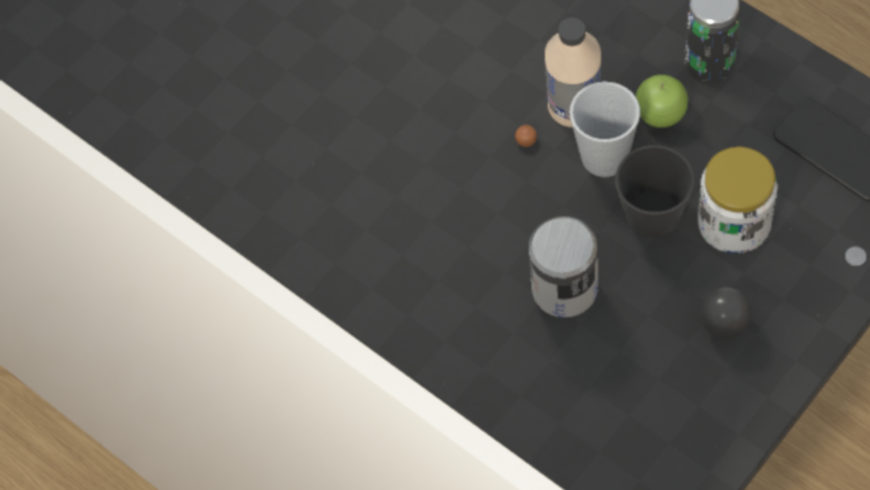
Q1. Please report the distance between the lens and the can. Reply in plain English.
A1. The camera is separated from the can by 6.7 feet.

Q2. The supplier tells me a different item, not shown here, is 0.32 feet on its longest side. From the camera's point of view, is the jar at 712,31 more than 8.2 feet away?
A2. No.

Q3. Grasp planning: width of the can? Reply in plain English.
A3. The span of the can from edge to edge is 0.2 feet.

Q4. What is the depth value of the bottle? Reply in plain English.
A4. The bottle has a depth from the camera of 7 feet.

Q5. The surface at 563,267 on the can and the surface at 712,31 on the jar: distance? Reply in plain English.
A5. The direct distance between the surface at 563,267 on the can and the surface at 712,31 on the jar works out to 1.1 feet.

